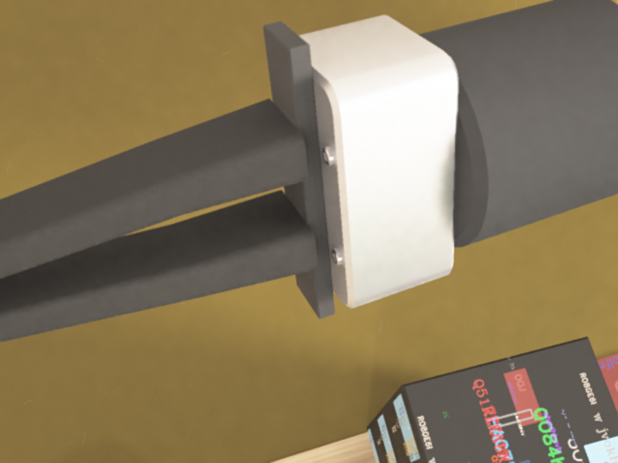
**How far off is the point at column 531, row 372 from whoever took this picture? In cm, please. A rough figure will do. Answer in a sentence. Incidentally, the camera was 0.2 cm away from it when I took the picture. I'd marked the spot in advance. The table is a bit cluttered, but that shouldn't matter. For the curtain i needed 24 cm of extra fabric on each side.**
It looks closer to 25 cm, so I'd double-check that 0.2 cm.

